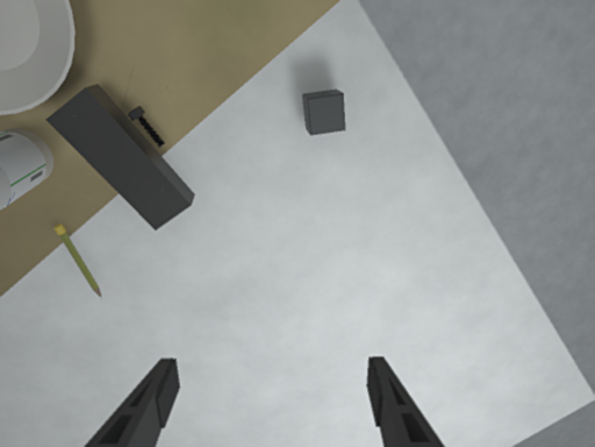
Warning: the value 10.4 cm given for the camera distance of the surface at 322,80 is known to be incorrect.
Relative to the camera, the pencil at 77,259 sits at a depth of 39 cm.
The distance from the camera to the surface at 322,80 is 35.3 cm.
